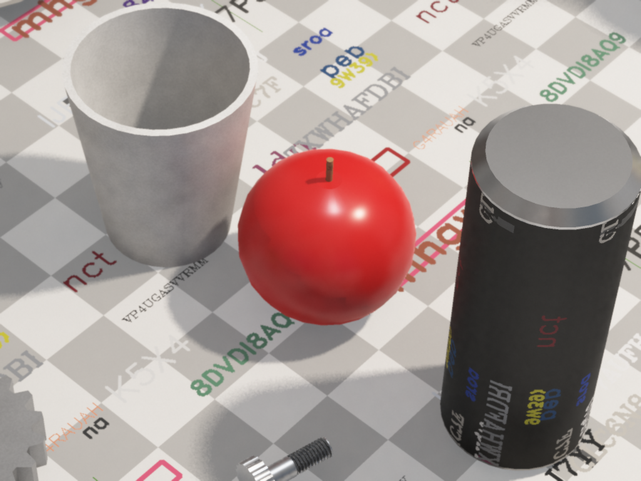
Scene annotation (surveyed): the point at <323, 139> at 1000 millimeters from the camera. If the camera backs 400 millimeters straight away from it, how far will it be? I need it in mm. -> 1400 millimeters
